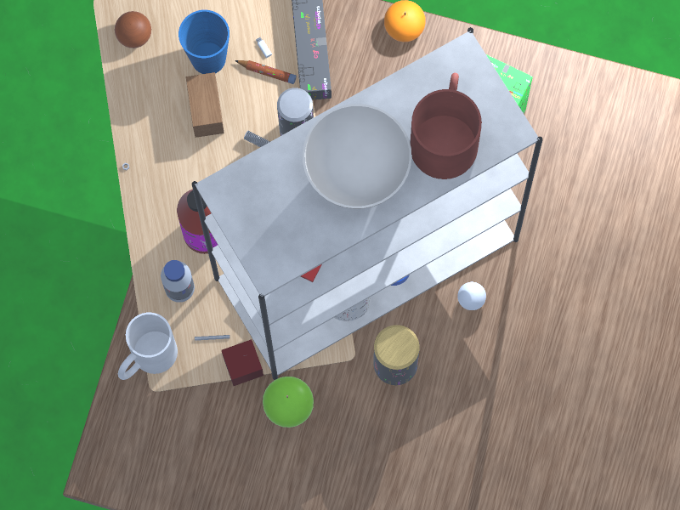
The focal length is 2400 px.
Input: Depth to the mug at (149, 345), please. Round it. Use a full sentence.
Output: The mug at (149, 345) has a depth from the camera of 3.6 meters.
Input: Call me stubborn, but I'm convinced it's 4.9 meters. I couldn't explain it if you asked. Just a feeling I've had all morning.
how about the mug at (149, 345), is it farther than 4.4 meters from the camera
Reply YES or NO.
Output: NO.
